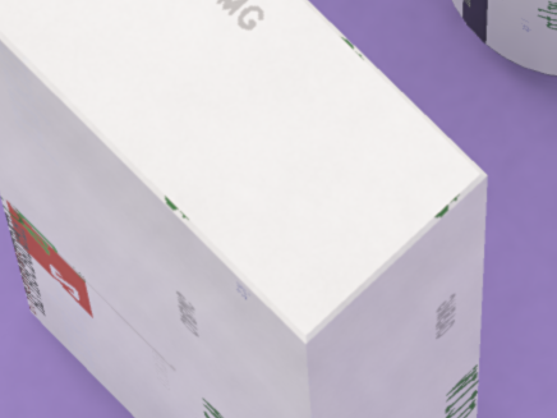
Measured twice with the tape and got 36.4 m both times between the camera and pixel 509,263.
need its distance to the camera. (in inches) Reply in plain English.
About 36.4 in, going by the photo. Is 36.4 m a typo?

